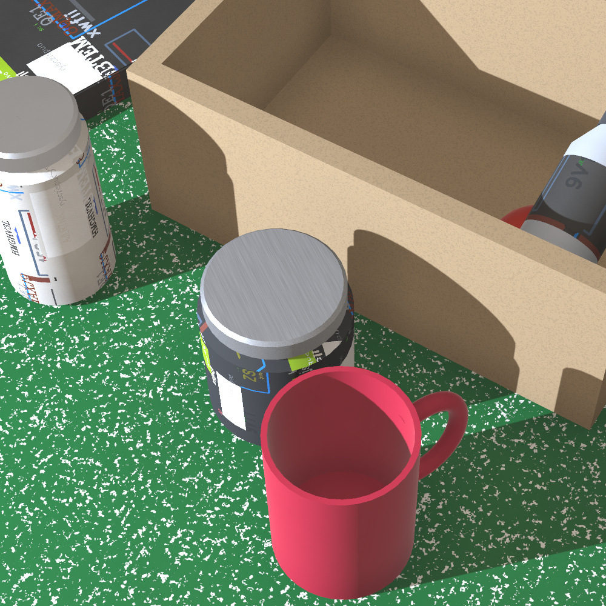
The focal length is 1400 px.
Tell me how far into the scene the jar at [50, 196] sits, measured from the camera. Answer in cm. 74.8 centimetres.
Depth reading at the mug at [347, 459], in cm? 74.4 centimetres.
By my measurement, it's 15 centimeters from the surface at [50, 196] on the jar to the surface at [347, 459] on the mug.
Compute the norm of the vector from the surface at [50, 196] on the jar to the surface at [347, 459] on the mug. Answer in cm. 15 centimetres.
